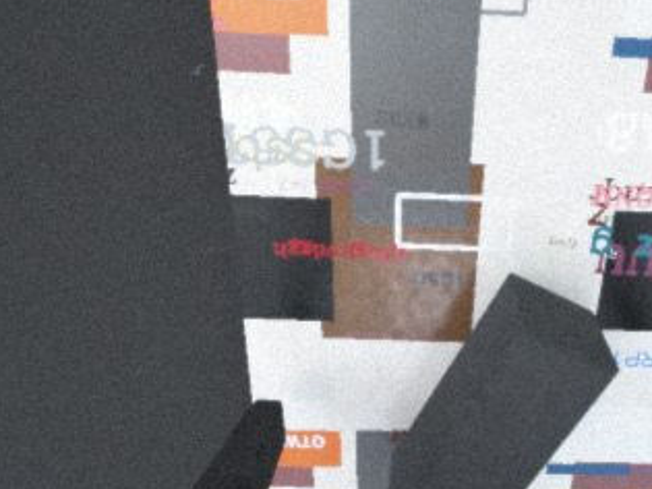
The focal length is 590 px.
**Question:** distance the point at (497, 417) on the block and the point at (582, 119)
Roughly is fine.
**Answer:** roughly 7 centimetres

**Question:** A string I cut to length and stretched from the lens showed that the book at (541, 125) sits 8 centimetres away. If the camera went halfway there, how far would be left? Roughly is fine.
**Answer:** 4 centimetres

